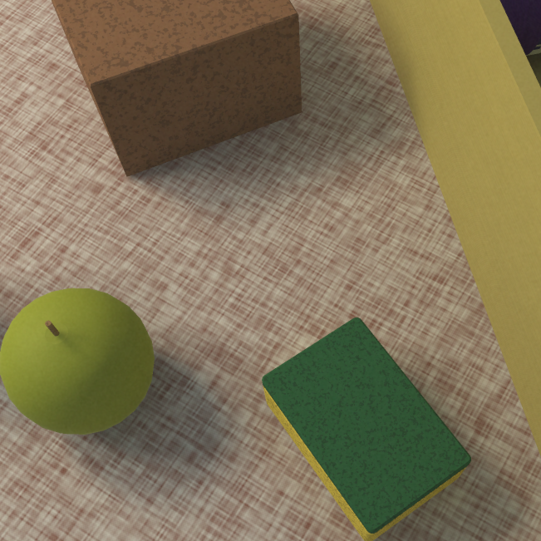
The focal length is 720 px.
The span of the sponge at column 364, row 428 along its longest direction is 87 mm.
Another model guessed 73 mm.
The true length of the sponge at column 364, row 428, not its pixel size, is 87 mm.
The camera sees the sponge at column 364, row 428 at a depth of 319 mm.
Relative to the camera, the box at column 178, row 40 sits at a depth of 355 mm.
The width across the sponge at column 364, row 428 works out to 59 mm.
